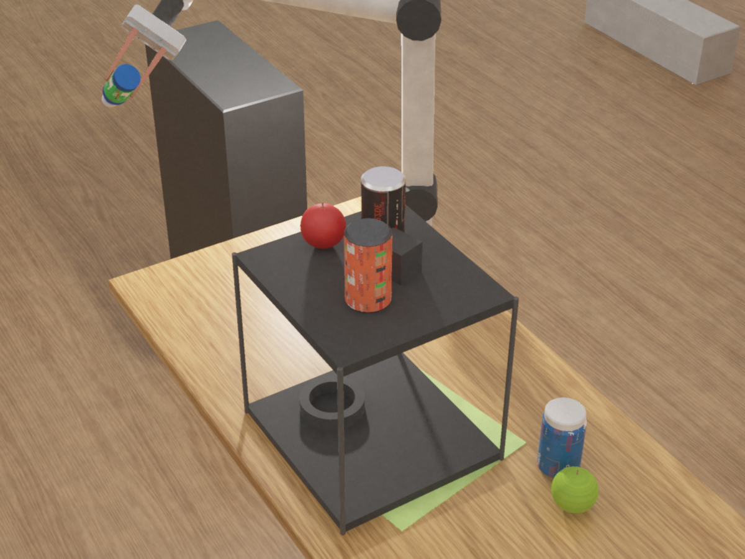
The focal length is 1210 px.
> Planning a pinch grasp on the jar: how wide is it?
7 cm
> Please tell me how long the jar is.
12 cm or so.
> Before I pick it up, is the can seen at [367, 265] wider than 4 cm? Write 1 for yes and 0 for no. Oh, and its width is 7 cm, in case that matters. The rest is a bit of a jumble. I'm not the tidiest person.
1.
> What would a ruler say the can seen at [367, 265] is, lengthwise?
14 cm.
